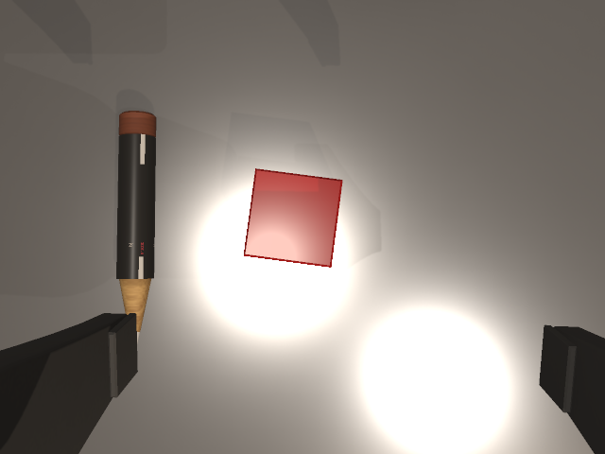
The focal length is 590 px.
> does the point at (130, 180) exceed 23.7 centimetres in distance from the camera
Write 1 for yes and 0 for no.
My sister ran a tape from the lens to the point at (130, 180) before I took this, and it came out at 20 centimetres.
0
